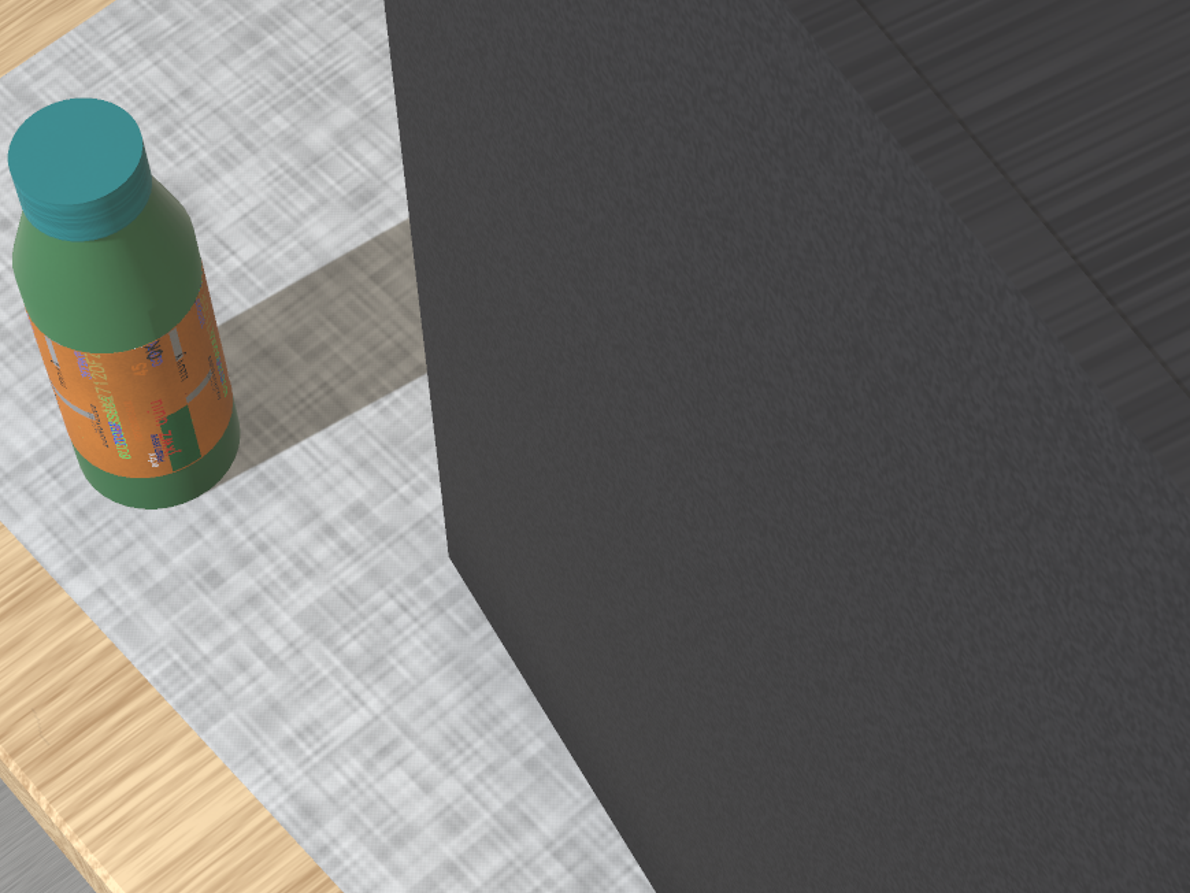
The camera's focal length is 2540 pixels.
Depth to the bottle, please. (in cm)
57.4

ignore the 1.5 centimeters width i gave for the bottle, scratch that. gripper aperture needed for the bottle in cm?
4.2

